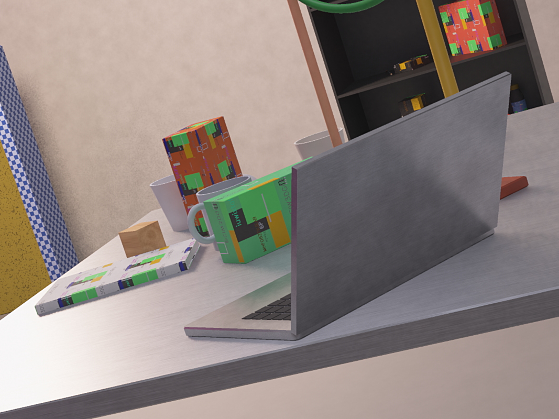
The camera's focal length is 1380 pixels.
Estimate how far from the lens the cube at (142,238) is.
215 centimeters
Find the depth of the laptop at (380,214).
143 centimeters
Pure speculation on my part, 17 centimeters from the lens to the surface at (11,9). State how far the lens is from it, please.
576 centimeters
